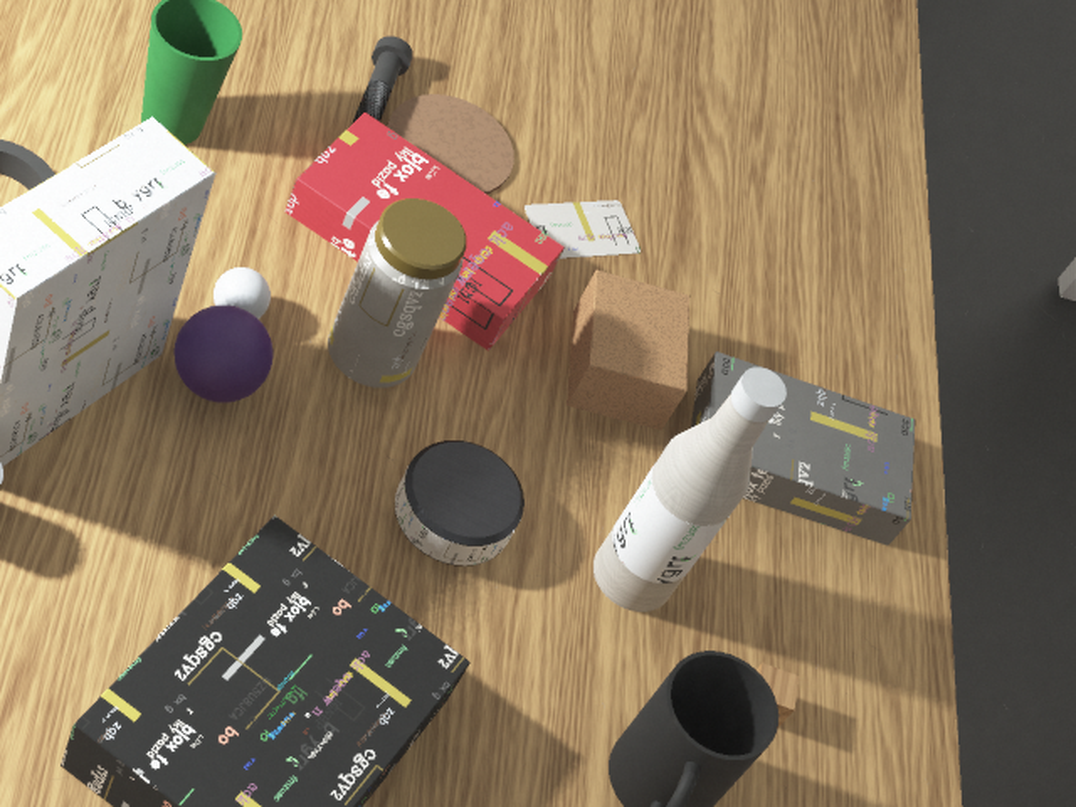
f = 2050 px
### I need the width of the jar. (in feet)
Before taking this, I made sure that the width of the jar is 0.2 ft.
0.2

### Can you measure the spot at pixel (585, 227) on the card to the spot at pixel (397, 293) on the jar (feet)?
0.9

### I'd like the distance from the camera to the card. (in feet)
5

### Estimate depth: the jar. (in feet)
4.2

